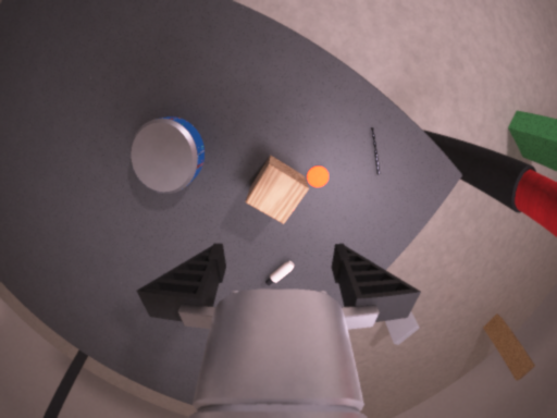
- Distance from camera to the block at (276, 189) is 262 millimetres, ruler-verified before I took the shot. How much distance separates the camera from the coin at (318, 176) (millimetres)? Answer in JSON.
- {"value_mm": 307}
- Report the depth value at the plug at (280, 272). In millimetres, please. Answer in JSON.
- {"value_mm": 356}
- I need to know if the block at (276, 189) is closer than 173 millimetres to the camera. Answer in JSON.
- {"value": false}
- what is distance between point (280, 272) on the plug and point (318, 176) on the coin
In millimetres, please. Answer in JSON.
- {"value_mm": 155}
